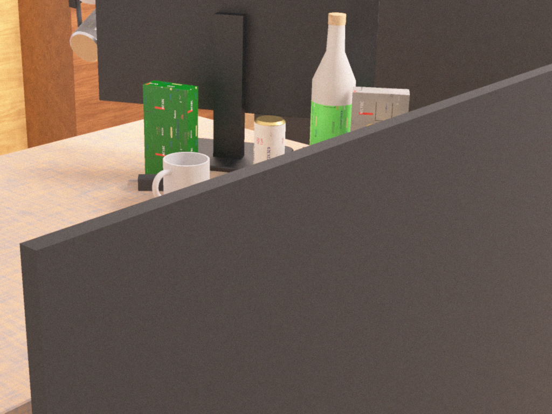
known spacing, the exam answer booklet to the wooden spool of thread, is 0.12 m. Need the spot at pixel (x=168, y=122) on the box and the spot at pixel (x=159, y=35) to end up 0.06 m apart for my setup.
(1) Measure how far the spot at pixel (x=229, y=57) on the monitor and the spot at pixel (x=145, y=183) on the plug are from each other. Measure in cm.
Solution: 28.6 centimetres
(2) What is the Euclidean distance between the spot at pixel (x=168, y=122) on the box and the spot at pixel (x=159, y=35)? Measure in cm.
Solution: 21.1 centimetres
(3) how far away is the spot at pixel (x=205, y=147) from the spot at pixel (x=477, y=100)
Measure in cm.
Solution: 78.1 centimetres
